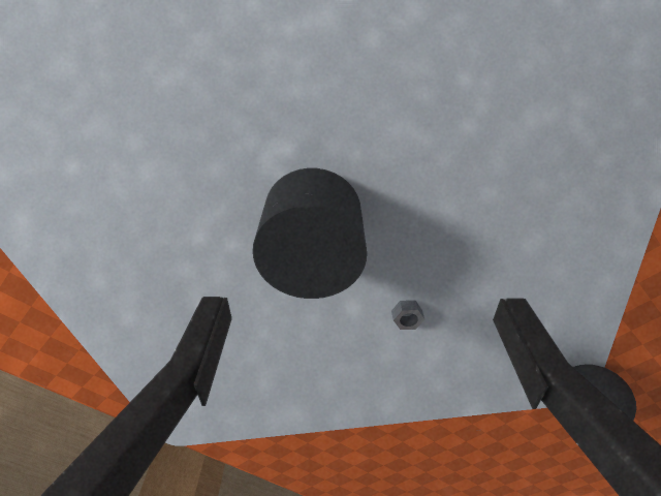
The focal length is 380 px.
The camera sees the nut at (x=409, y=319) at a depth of 23 centimeters.
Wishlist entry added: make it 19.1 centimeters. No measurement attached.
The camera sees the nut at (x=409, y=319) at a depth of 23 centimeters.
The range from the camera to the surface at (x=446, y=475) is 35.2 centimeters.
